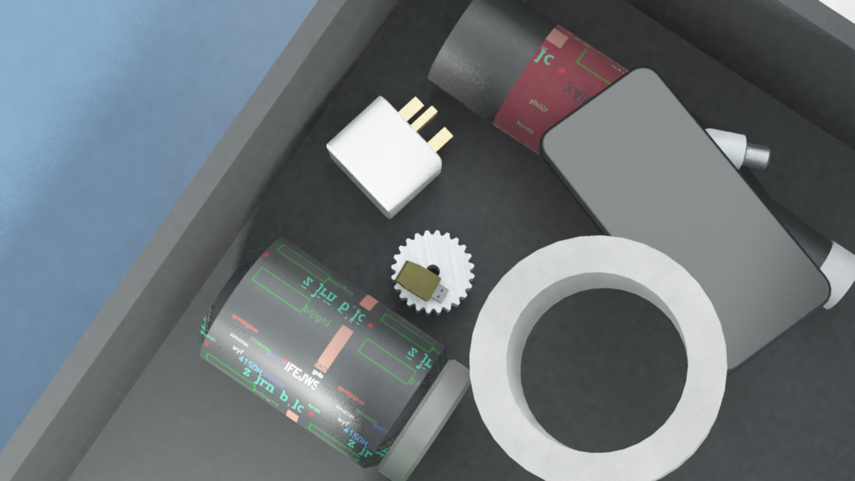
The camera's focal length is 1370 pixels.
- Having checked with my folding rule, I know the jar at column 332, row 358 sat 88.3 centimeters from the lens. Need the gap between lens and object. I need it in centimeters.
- 88.3 centimeters.
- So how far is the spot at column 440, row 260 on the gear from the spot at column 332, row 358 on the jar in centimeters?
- Around 12.2 centimeters.
